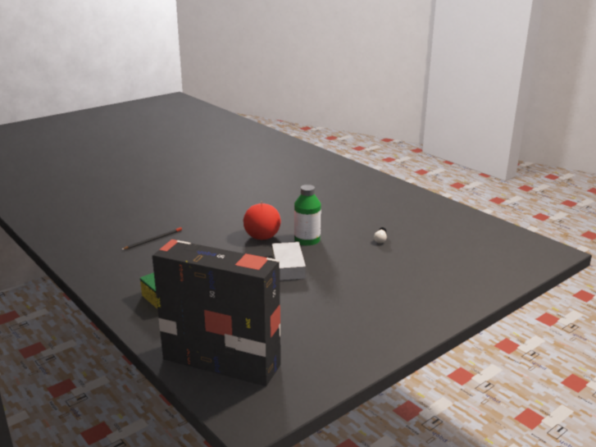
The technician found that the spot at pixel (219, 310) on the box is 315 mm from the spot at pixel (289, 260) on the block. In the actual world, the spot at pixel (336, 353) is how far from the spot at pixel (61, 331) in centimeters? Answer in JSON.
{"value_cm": 122.8}

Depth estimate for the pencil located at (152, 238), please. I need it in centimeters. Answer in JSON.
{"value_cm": 131.3}

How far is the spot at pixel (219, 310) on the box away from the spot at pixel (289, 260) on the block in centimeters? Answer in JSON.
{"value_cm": 31.5}

